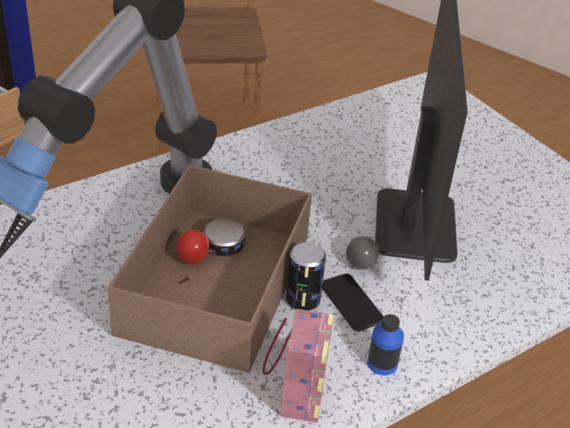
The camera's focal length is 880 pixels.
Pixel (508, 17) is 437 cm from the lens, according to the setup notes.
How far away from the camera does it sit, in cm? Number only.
437

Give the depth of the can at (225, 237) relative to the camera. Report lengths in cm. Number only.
175

